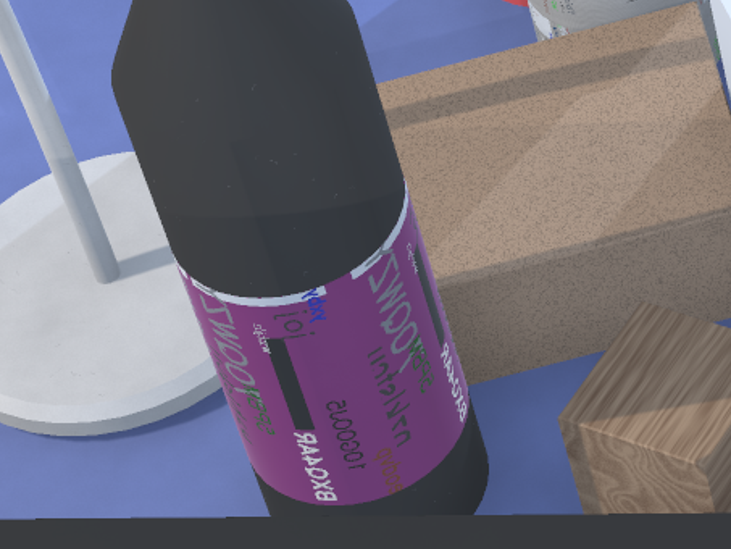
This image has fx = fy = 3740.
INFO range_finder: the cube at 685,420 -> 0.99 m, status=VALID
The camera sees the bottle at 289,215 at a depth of 0.94 m.
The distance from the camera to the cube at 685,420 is 0.99 m.
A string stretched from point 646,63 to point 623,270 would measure 0.07 m.
